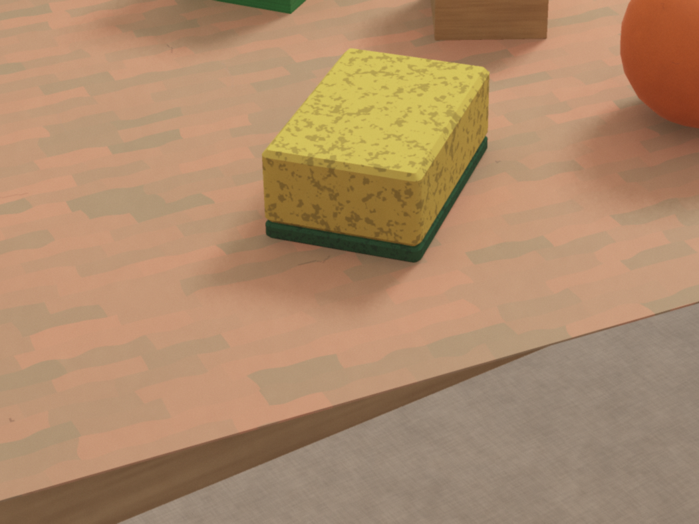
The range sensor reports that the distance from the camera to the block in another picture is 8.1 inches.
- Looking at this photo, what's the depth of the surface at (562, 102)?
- ~27.2 inches
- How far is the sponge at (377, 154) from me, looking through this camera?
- ~23.1 inches
